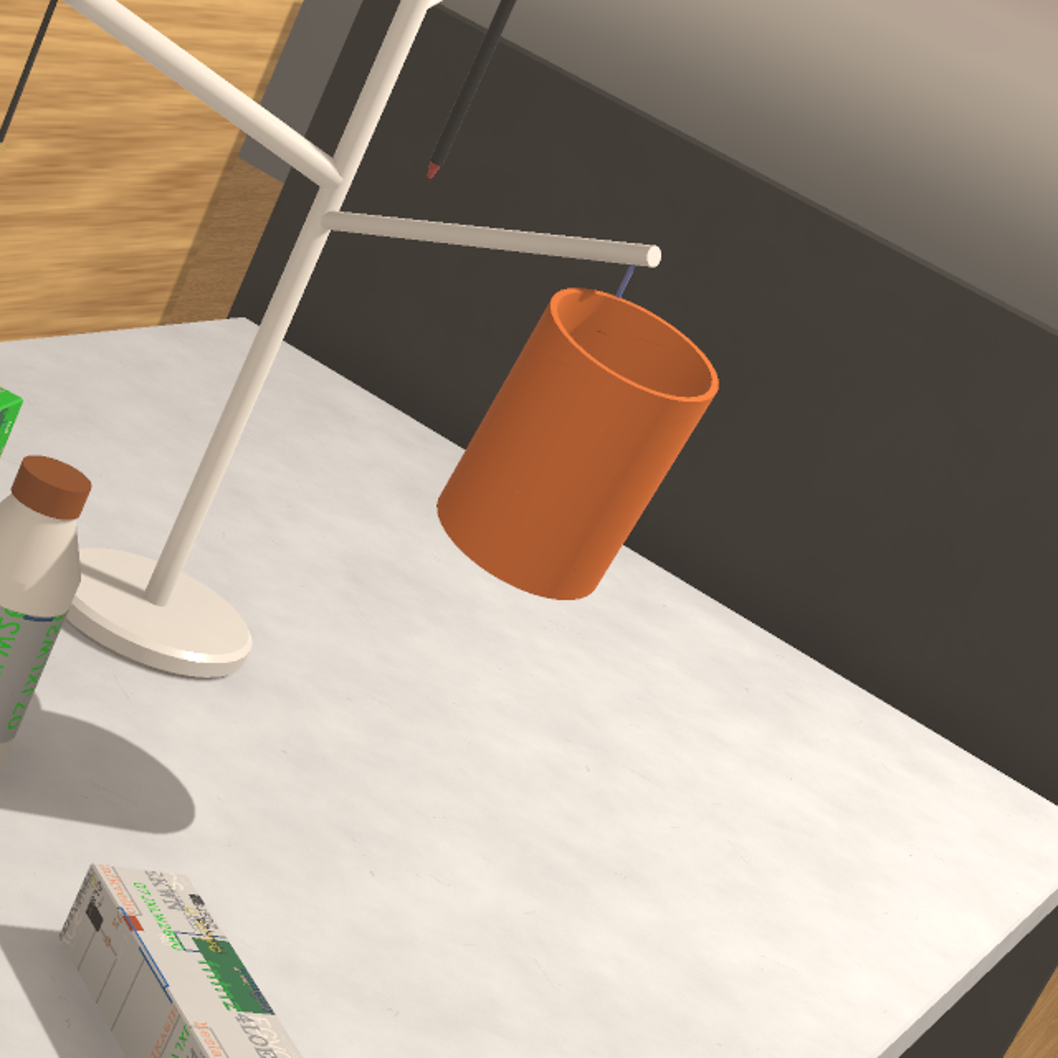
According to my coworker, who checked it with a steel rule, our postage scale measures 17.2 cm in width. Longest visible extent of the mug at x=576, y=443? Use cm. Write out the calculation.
Depth ≈ 113.2 cm
Endpoints: (496, 575), (652, 314)
Apparent size = sqrt((652 - 496)^2 + (575 - 314)^2) = 304 px
Focal length ≈ 2760 px
True size = depth * apparent size / focal length = 113.2 * 304 / 2760 = 12.5 cm
